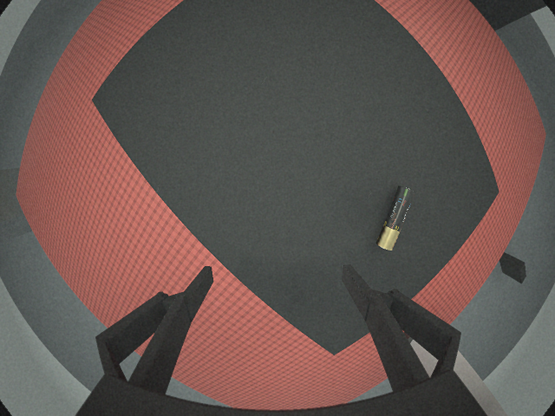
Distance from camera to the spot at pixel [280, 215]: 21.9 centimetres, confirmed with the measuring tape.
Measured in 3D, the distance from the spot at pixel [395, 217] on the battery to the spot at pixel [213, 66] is 25.8 centimetres.
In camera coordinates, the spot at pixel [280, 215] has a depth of 21.9 centimetres.
